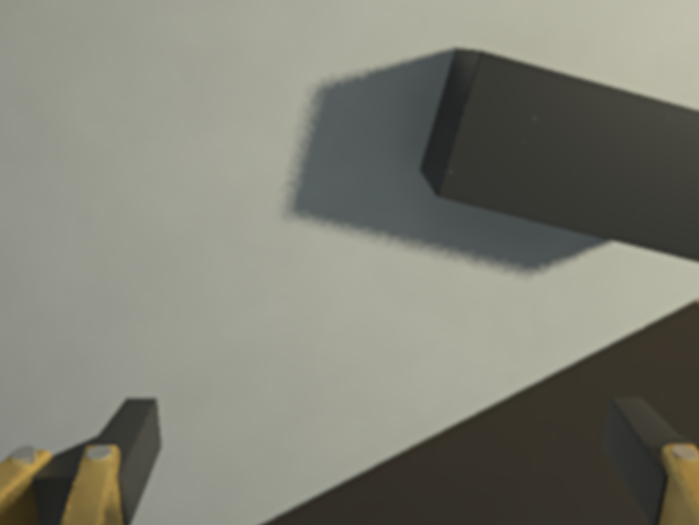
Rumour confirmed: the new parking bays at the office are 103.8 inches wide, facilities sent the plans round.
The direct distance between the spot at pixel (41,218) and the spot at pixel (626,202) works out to 16.6 inches.
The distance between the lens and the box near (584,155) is 17 inches.
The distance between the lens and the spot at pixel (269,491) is 24 inches.
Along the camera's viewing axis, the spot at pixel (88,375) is 22.4 inches out.
